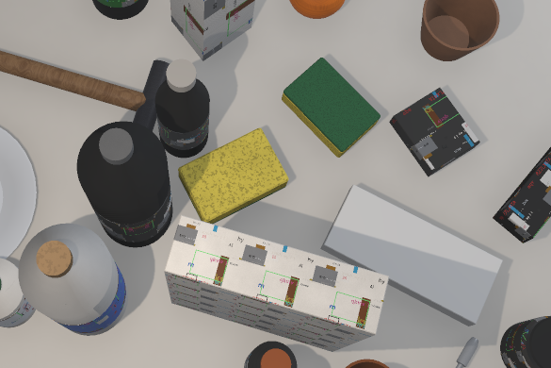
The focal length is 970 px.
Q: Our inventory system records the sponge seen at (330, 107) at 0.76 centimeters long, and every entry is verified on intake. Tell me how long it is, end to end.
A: It looks closer to 10.2 centimeters, so I'd double-check that 0.76 centimeters.
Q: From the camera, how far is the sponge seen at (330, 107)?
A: 116.7 centimeters
